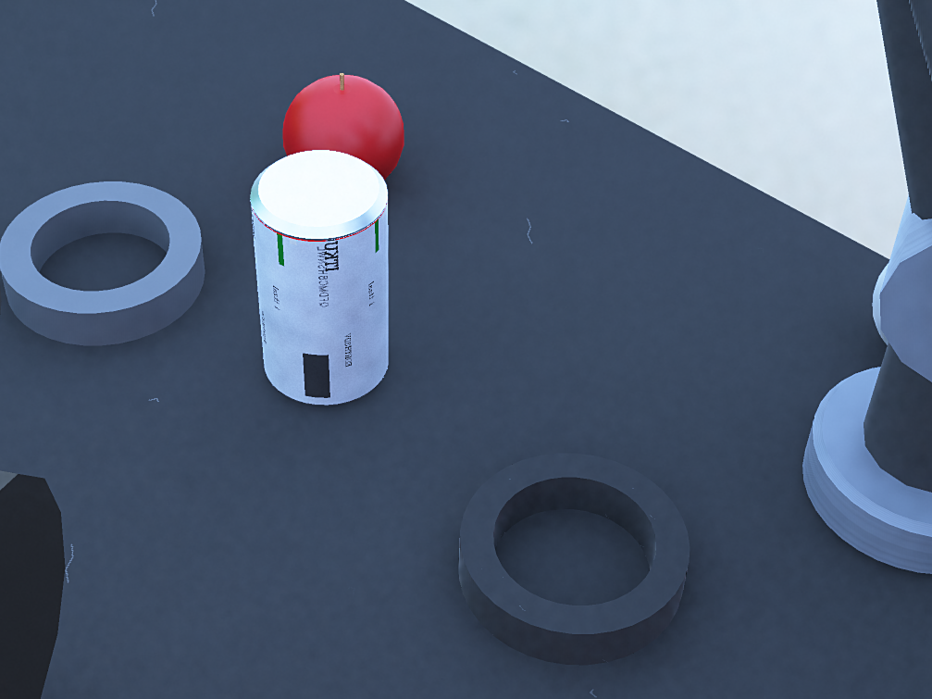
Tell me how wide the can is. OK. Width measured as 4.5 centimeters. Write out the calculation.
True size = 4.5 cm (given)
Answer: 4.5 cm
